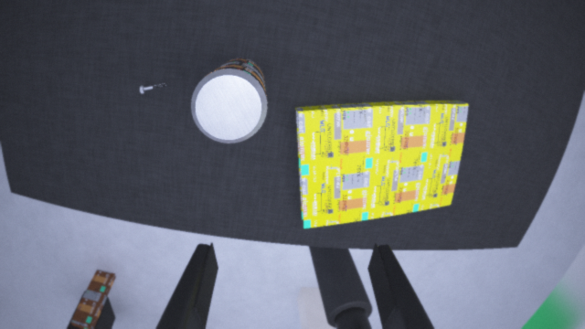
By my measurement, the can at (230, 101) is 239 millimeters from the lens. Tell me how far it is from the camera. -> 239 millimeters
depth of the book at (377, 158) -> 445 millimeters
